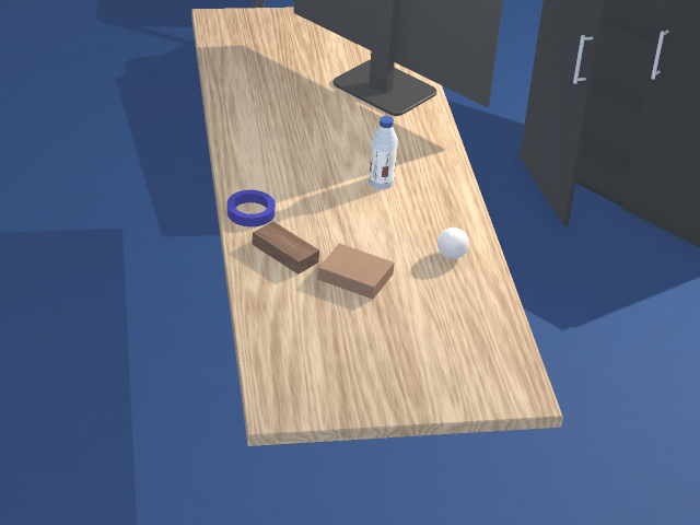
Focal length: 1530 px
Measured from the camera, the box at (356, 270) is 3.14 meters away.
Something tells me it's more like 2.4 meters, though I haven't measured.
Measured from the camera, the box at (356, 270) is 3.14 meters away.
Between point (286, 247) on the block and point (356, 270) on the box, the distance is 0.16 meters.
